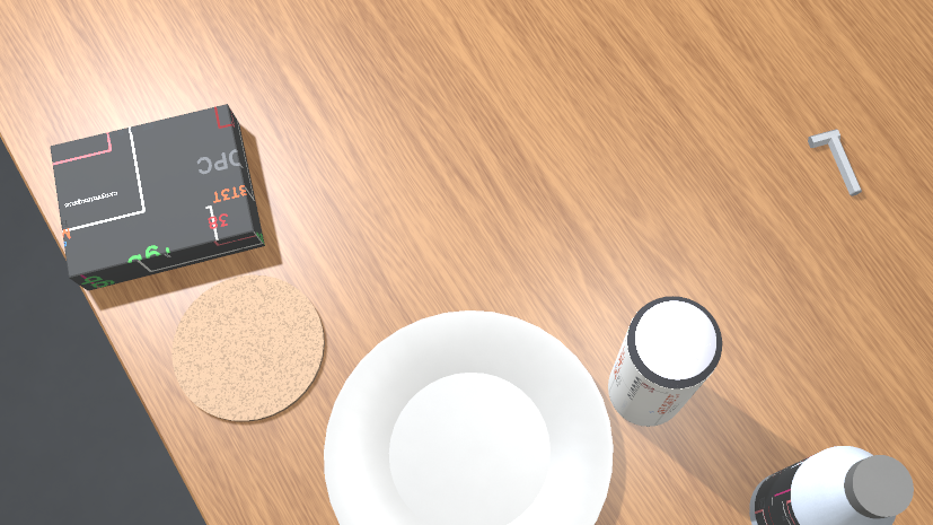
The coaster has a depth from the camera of 646 mm.
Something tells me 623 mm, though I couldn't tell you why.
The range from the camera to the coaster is 646 mm.
